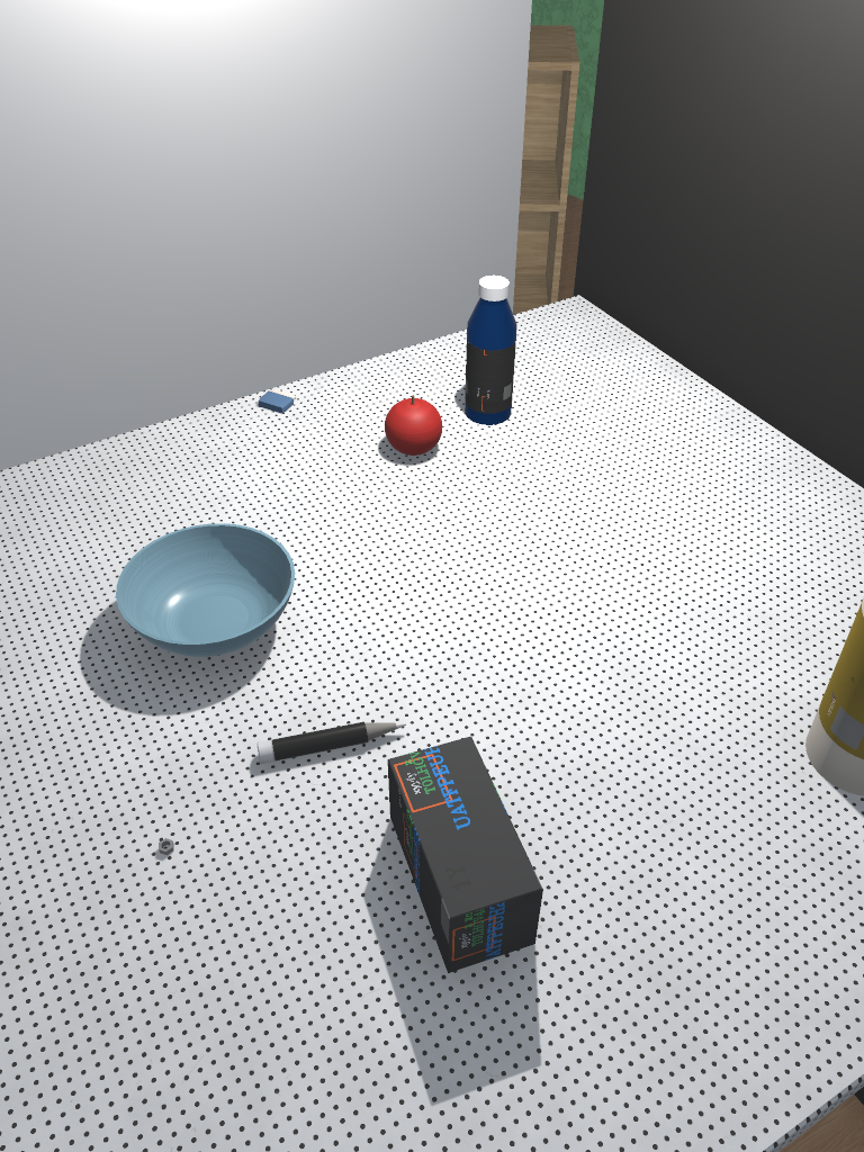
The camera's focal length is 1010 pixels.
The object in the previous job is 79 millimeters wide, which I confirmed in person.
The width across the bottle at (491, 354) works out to 49 millimeters.
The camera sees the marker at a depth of 771 millimeters.
